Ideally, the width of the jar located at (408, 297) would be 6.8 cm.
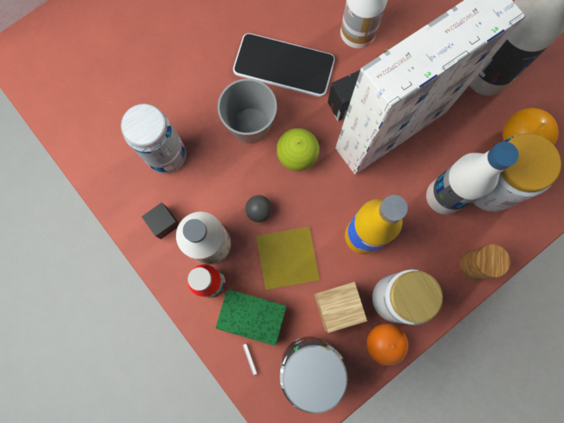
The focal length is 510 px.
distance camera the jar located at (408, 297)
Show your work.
True span: about 7.2 cm
Opposite edges: (404, 323), (410, 270)
Span in pixels = sqrt((410 - 404)^2 + (323 - 270)^2) = 53 px
Depth = focal length * true span / span in pixels = 510 * 7.2 / 53 = 69.3 cm
